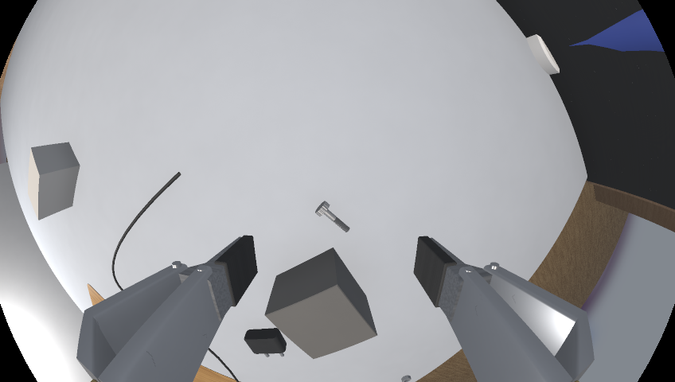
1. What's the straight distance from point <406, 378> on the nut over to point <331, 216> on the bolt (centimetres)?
29.3 cm
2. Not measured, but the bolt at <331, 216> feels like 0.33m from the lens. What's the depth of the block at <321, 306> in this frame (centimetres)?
Looks like 13.3 cm.
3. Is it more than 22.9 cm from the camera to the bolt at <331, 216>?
No
